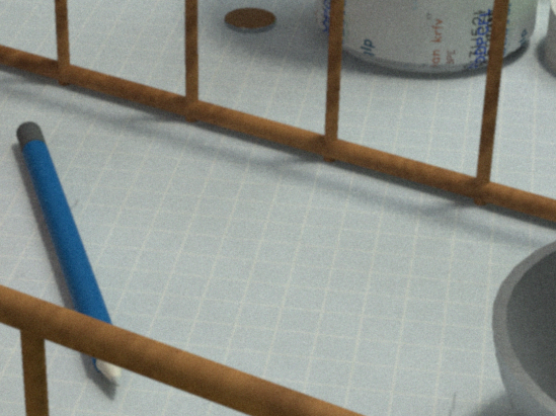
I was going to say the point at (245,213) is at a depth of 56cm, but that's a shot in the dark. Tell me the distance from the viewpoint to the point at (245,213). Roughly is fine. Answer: 47cm.
